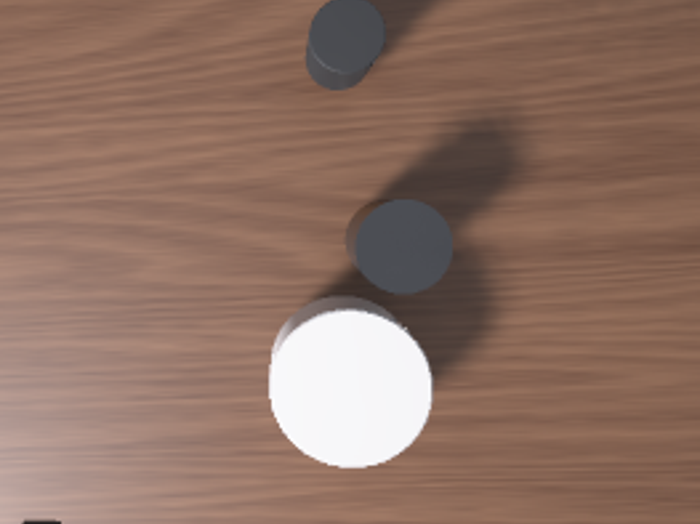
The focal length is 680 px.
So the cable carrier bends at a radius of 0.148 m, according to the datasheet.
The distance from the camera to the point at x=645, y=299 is 0.278 m.
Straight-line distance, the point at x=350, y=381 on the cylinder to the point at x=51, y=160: 0.141 m.
